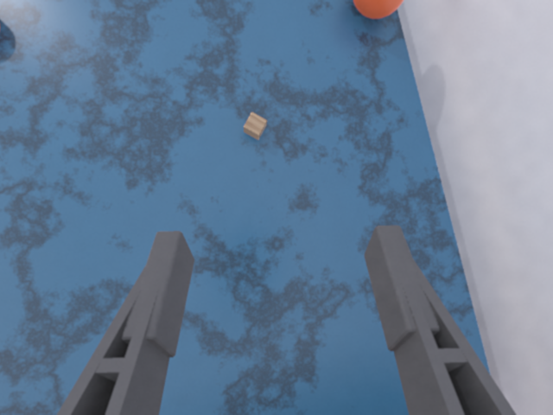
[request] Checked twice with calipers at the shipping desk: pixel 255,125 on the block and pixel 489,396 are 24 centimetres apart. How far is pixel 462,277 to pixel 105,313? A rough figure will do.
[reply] 35 centimetres.
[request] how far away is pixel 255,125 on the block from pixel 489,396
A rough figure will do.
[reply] 24 centimetres.
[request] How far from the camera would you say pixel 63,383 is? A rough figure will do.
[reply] 24 centimetres.
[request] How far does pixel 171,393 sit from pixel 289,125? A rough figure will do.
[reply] 27 centimetres.
